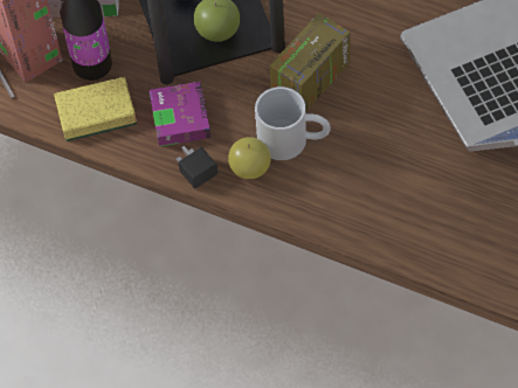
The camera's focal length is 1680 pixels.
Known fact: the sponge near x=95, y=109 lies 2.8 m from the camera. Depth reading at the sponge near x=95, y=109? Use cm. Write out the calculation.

Depth ≈ 280.0 cm (your figure)
So the depth is 280.0 cm.
